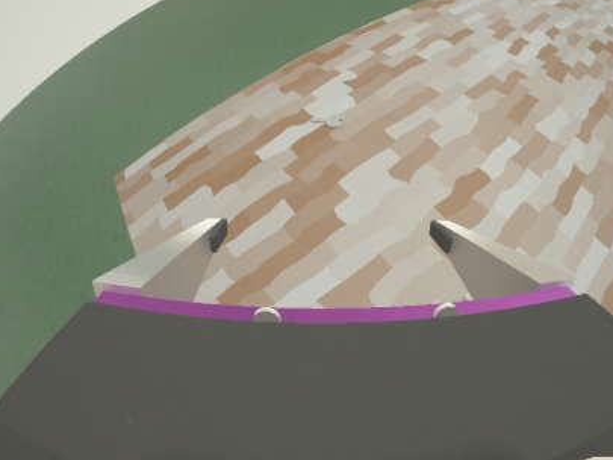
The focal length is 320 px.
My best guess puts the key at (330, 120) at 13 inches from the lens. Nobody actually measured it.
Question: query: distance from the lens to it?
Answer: 16.5 inches.

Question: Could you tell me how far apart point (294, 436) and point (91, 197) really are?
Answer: 77.1 inches.

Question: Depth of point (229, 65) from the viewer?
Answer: 73.9 inches.

